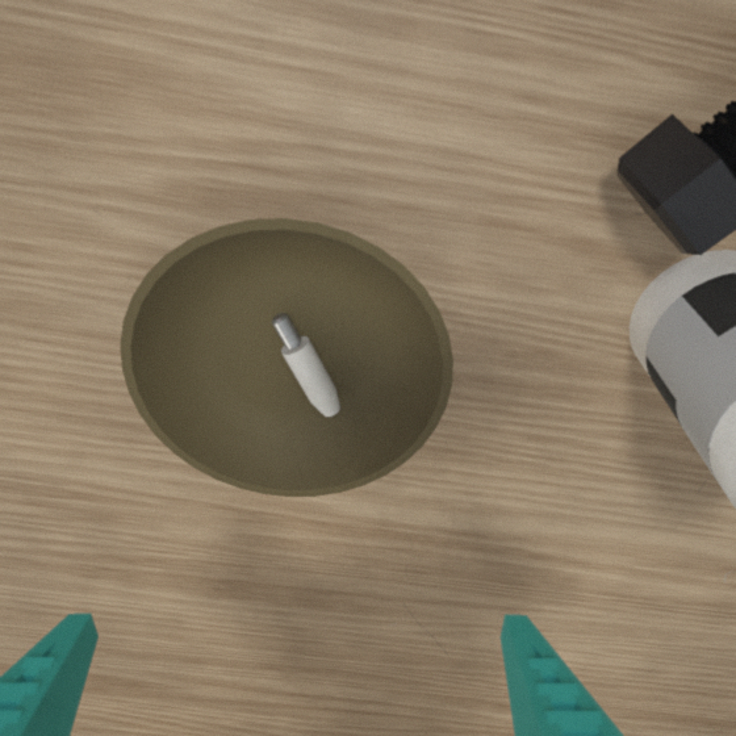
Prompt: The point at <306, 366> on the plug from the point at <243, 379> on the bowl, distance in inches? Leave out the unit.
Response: 1

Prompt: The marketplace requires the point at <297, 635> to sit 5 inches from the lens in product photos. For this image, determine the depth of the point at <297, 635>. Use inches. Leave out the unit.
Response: 11.5

